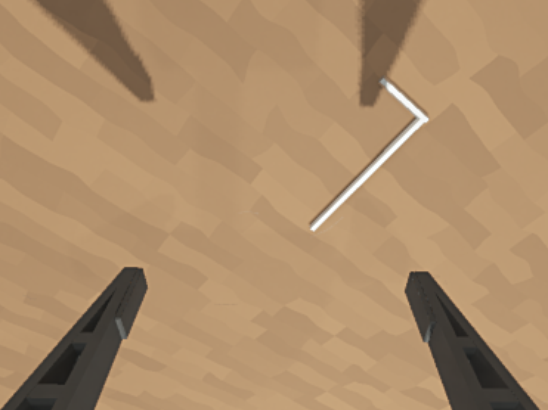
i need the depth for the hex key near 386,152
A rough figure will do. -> 18 cm
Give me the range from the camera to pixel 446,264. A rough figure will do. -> 22 cm
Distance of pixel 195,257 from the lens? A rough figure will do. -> 22 cm
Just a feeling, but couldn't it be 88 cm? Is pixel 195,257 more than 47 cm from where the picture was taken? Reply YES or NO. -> NO
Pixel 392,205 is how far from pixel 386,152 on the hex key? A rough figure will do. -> 3 cm
